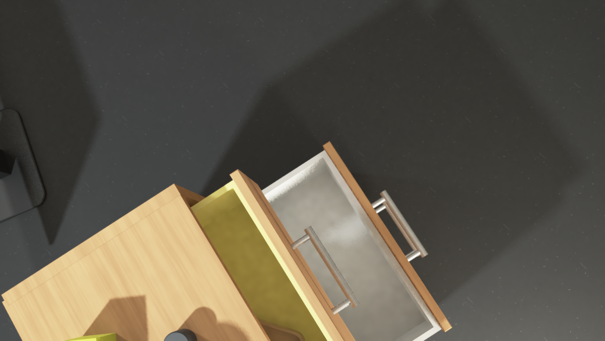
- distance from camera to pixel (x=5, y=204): 134 cm
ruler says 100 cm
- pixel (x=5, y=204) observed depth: 100 cm
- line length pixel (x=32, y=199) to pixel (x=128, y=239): 49 cm
